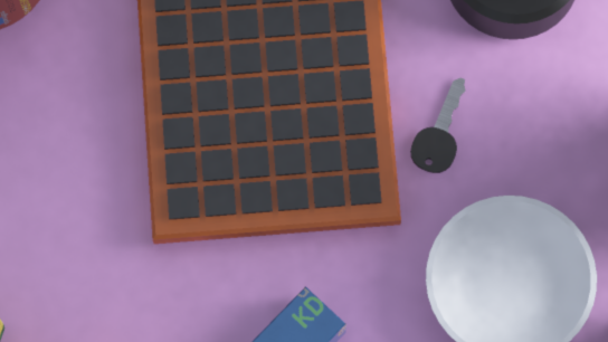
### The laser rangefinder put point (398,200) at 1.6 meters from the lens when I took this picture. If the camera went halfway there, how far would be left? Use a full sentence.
Going by the figure you gave, it's 0.8 meters.

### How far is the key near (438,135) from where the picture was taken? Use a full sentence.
The depth of the key near (438,135) is 1.62 meters.

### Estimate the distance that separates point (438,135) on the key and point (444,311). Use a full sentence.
Measured in 3D, the distance from point (438,135) on the key to point (444,311) is 0.12 meters.

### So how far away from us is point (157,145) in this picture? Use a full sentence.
The distance from the camera to point (157,145) is 1.61 meters.

